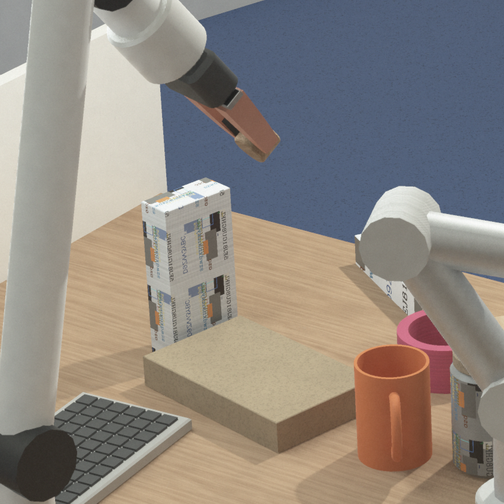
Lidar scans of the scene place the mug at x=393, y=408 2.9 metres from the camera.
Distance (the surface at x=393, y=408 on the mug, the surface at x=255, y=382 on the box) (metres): 0.21
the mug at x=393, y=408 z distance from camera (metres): 2.9
